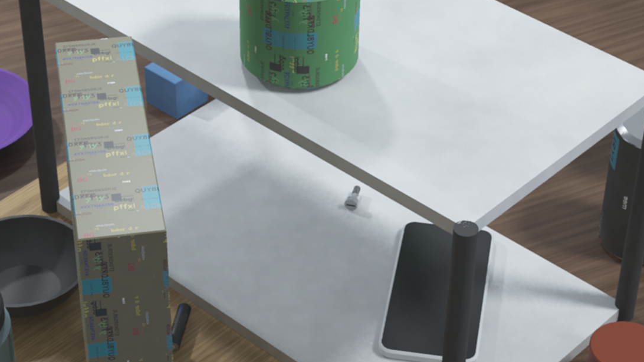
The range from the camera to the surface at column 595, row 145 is 149.5 centimetres.
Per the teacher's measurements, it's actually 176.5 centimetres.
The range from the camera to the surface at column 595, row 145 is 176.5 centimetres.
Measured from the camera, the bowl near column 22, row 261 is 159.6 centimetres away.
